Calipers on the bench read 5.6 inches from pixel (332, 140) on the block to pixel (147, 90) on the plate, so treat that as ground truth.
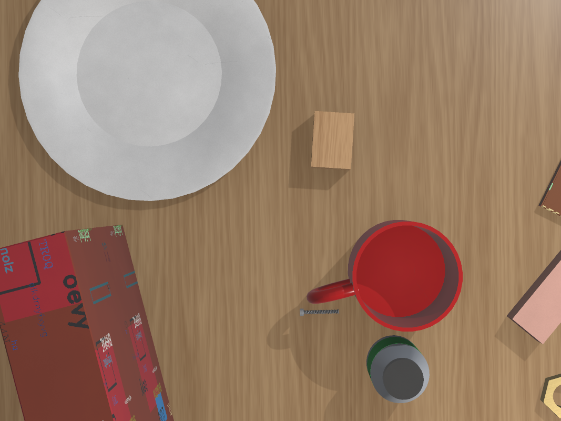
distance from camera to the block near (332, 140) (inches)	40.1
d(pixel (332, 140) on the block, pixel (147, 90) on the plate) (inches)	5.6
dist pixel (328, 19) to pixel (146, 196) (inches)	7.2
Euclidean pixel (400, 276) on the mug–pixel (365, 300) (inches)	1.2
